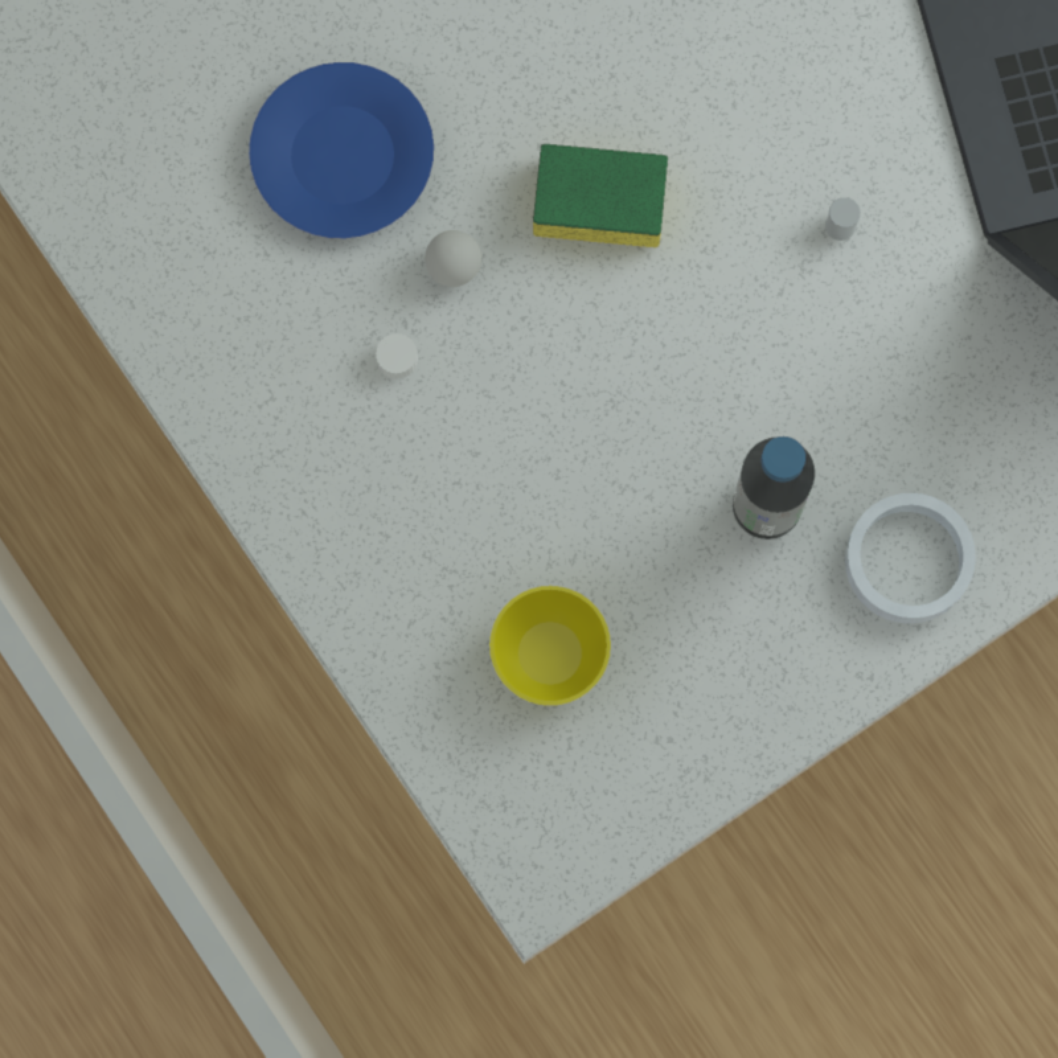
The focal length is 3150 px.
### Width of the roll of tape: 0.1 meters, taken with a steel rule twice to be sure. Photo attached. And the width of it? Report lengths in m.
Based on your figure, 0.1 meters.

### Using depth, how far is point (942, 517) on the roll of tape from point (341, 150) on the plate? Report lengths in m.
It comes to 0.6 meters.

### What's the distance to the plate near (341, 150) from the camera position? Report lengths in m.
The camera is 2.5 meters from the plate near (341, 150).

